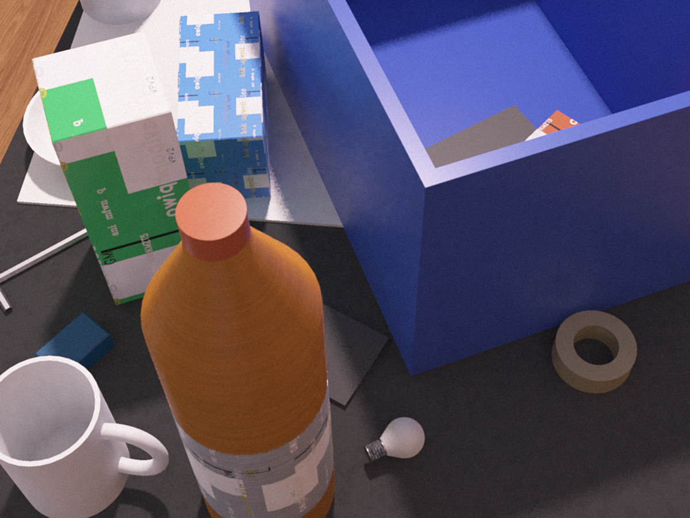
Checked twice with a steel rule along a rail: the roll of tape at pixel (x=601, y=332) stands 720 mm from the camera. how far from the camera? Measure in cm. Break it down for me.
Depth: about 72.0 cm (from the question)
Answer: 72.0 cm
